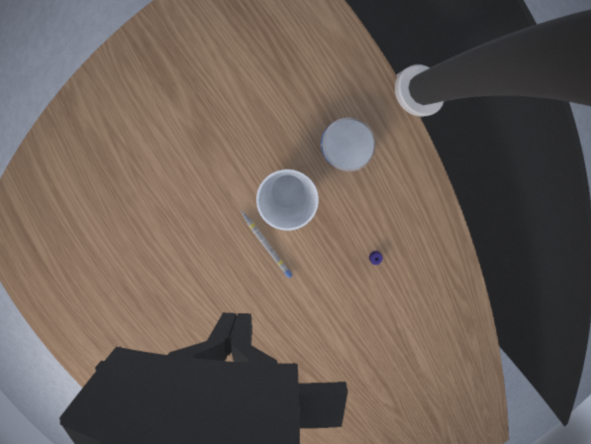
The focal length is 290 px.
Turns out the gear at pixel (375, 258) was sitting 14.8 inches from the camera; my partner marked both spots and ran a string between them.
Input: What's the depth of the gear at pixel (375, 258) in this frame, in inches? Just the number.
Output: 14.8
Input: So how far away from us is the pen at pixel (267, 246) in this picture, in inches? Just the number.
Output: 14.3
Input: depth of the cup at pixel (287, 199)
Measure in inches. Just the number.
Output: 13.8
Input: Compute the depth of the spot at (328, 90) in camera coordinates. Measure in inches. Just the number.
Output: 12.6
